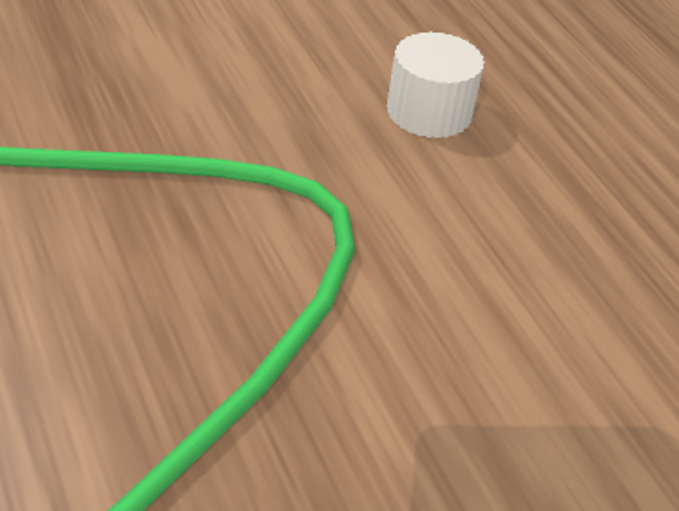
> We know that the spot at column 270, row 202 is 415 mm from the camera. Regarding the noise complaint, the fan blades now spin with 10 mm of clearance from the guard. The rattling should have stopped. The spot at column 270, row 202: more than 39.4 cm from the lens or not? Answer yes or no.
Yes.
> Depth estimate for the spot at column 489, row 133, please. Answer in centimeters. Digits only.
46
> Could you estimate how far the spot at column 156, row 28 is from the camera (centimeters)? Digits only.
49.5
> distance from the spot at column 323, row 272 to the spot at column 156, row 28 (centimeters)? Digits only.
17.2
